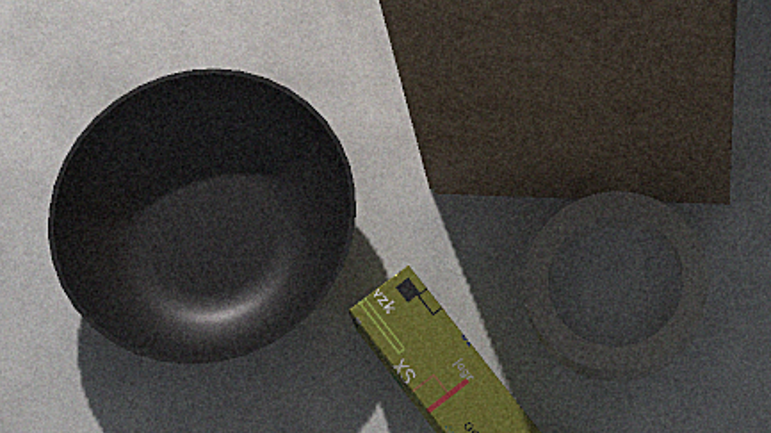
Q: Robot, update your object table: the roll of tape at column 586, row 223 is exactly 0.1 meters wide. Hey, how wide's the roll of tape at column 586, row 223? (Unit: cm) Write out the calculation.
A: Actual size = 10.0 cm (your figure)
No estimate is needed, so the answer is 10.0 cm.
